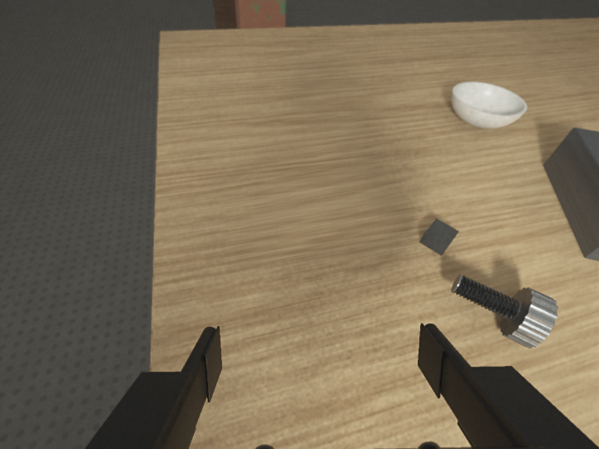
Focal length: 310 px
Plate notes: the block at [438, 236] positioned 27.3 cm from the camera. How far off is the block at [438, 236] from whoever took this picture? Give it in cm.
27.3 cm

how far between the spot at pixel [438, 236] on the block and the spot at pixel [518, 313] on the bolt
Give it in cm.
approximately 8.3 cm

